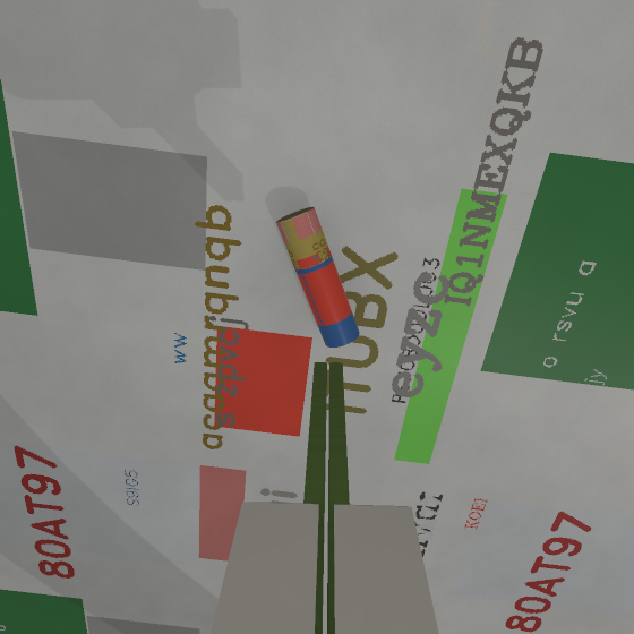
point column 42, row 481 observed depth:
26 centimetres.
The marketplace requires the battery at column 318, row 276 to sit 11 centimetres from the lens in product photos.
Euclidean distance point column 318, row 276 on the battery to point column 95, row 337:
12.9 centimetres.
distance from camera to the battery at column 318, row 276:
18.3 centimetres.
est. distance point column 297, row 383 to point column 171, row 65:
16 centimetres.
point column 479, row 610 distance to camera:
29.3 centimetres.
